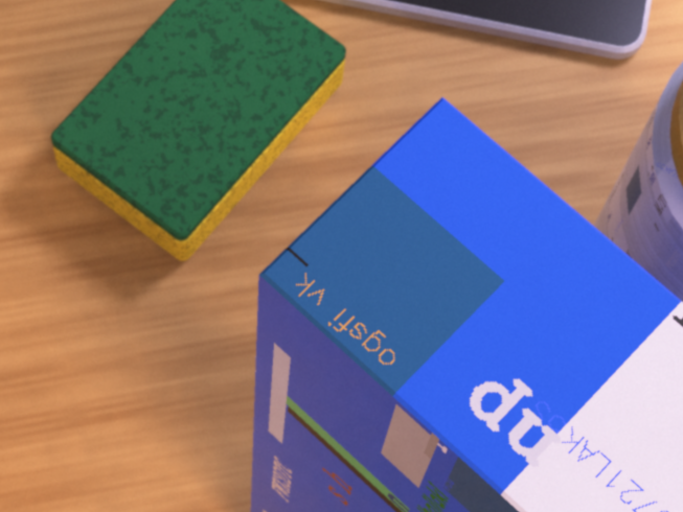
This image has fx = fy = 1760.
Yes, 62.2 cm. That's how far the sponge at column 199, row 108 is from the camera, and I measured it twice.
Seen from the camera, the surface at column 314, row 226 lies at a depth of 34.9 cm.
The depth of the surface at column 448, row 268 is 34.8 cm.
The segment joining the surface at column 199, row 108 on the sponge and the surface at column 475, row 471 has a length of 31.2 cm.
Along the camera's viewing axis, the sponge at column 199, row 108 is 62.2 cm out.
